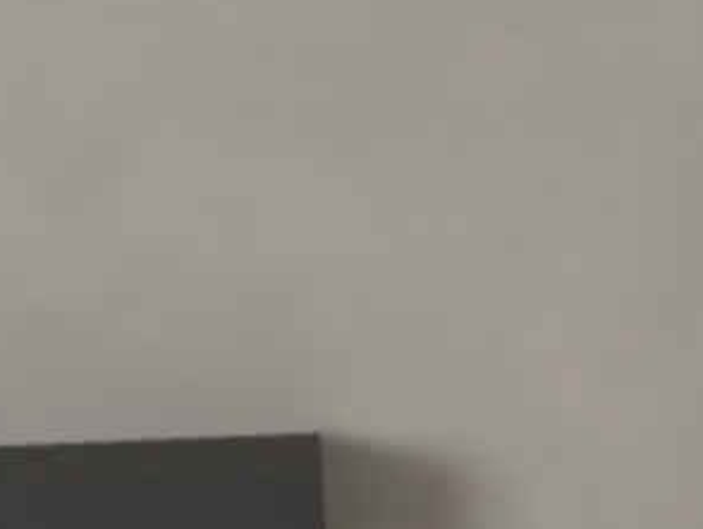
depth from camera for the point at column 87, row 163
8.2 inches
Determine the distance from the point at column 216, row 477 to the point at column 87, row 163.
2.2 inches
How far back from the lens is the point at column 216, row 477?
7.6 inches
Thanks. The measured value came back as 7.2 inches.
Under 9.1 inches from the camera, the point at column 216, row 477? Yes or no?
yes
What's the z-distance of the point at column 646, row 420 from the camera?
8.2 inches
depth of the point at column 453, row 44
7.8 inches
